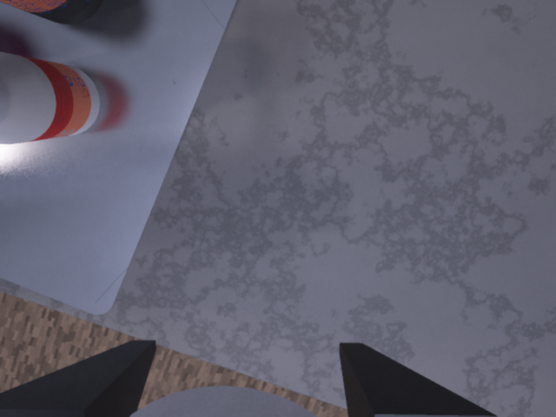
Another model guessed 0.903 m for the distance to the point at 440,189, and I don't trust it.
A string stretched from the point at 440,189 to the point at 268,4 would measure 0.171 m.
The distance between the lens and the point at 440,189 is 0.315 m.
